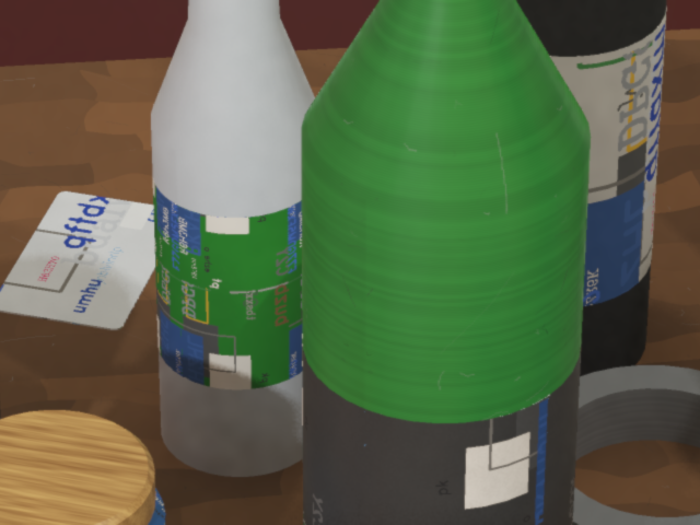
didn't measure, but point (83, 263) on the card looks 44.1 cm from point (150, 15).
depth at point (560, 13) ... 130.7 cm
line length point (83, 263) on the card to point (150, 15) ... 142.8 cm
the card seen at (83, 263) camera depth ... 147.2 cm
